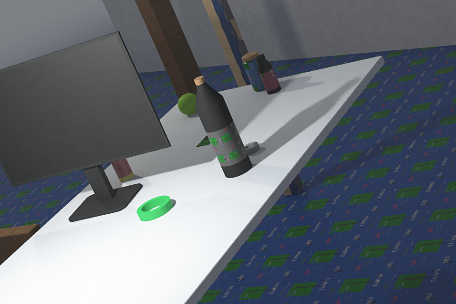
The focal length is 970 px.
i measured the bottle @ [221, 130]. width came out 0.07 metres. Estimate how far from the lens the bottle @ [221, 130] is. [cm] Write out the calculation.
Physical size: about 7.0 cm, as given
Endpoints: (205, 132), (233, 120)
Apparent size = sqrt((233 - 205)^2 + (132 - 120)^2) = 30 px
Depth = focal length * physical size / apparent size = 970 * 7.0 / 30 = 226.3 cm
